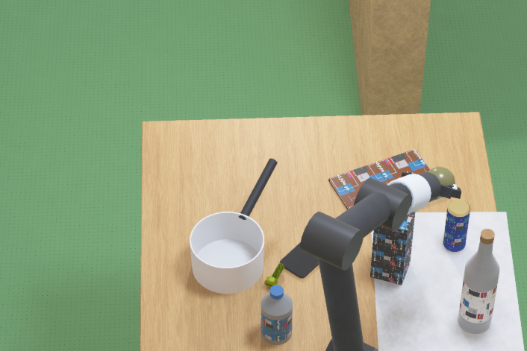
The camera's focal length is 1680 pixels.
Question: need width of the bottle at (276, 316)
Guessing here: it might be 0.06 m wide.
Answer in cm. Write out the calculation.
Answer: Depth: about 367.7 cm
Opposite edges: (261, 315), (292, 315)
Size in the image = 292 - 261 = 31 px
Real size = depth * size in the image / focal length = 367.7 * 31 / 1680 = 6.8 cm
